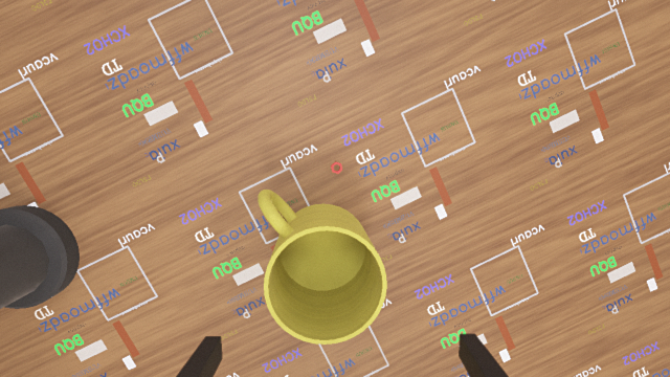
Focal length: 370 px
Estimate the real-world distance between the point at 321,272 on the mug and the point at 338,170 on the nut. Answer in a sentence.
Taking depth into account, the point at 321,272 on the mug and the point at 338,170 on the nut are 3.9 in apart.
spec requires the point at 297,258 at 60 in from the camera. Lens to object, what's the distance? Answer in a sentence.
The z-distance from the camera to the point at 297,258 is 13.7 in.
